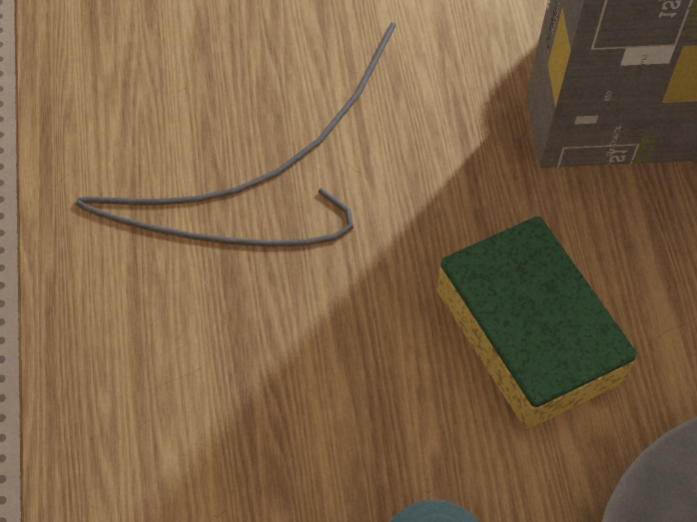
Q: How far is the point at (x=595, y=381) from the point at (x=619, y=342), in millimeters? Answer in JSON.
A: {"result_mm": 25}
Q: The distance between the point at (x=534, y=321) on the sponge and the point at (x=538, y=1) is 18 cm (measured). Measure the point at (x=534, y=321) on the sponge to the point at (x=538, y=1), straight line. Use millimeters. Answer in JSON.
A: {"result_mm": 180}
